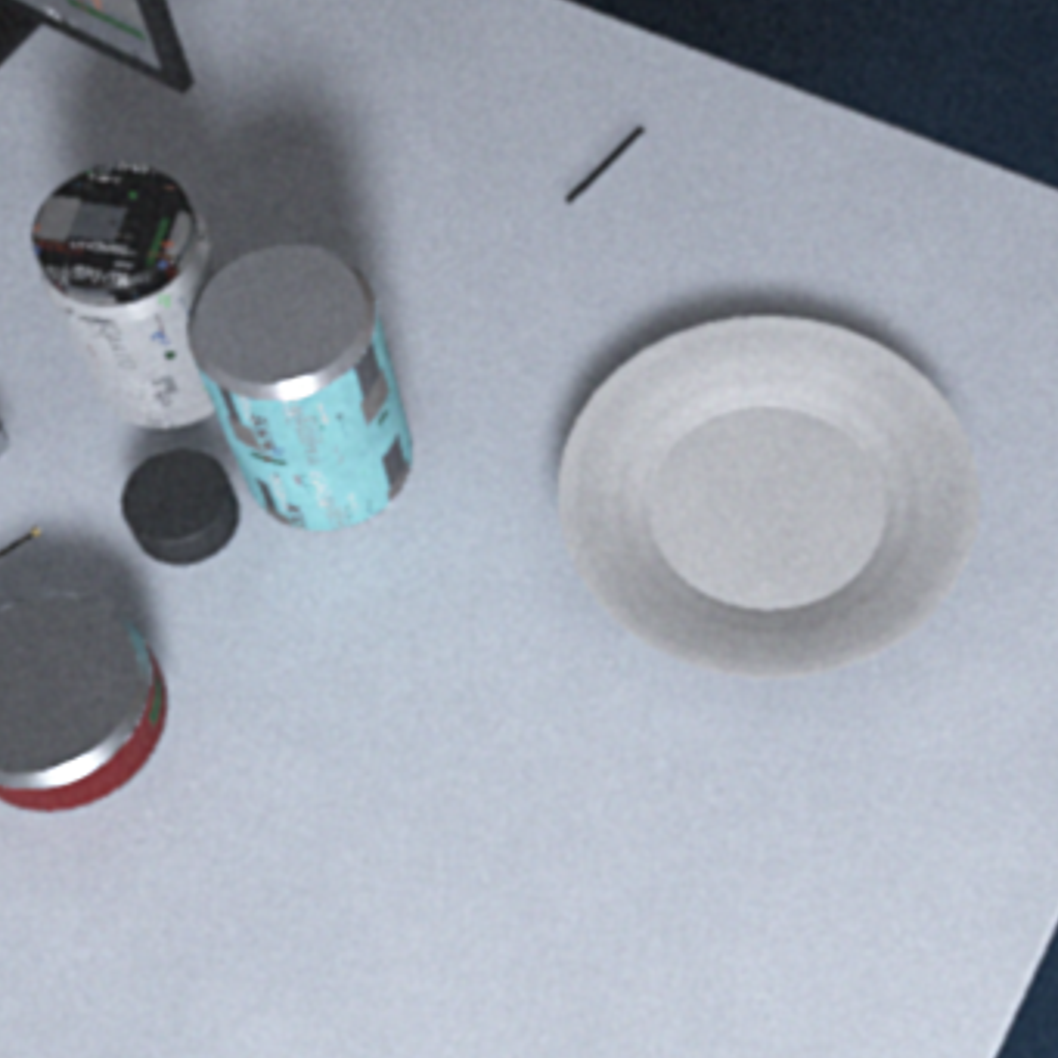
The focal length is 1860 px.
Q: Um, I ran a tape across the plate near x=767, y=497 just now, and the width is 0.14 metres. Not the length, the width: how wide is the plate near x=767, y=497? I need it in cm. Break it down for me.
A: Real size ~ 14.0 cm (your figure)
There's nothing to calculate: the width is 14.0 cm.
